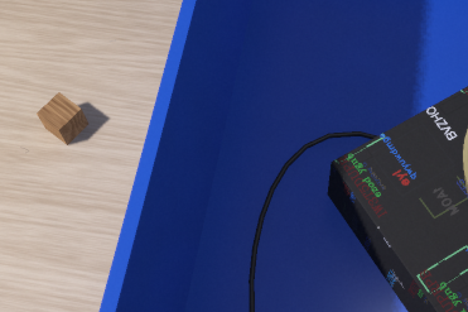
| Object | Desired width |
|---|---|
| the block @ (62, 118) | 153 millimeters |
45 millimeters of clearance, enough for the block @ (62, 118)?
yes
